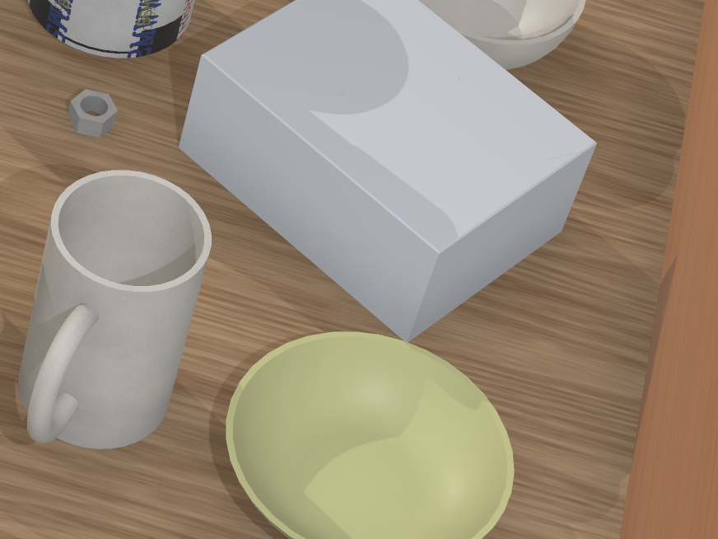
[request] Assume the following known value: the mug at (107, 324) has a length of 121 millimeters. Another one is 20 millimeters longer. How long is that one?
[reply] 141 millimeters
